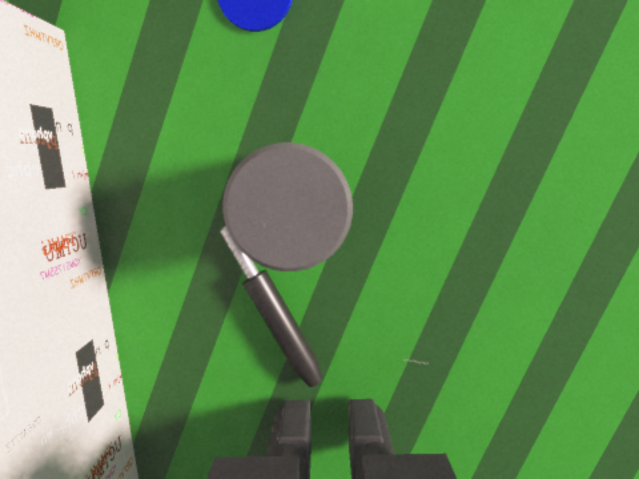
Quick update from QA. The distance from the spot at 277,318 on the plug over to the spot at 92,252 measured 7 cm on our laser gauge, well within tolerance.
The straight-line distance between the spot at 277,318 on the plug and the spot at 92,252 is 7 cm.
